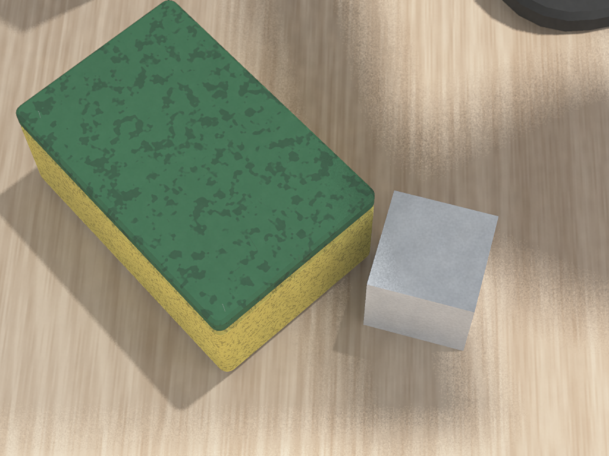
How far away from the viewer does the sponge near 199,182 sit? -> around 35.4 centimeters
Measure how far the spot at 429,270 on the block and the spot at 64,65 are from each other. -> around 14.2 centimeters
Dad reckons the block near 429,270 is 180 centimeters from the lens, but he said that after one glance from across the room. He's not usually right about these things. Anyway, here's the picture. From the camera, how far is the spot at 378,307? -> around 36.3 centimeters
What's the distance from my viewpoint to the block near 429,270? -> around 35.2 centimeters
